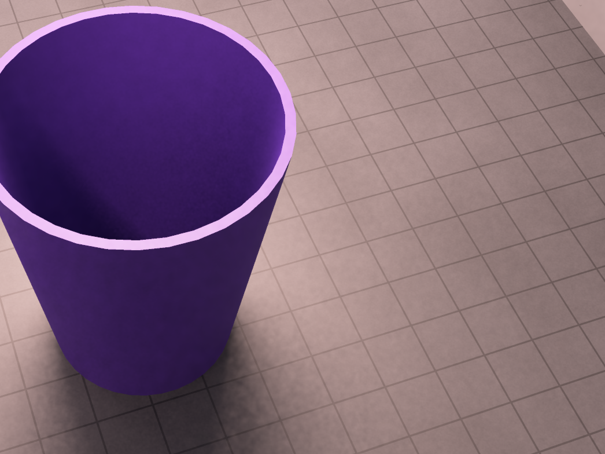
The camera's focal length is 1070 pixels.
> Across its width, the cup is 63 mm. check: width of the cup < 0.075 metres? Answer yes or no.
yes
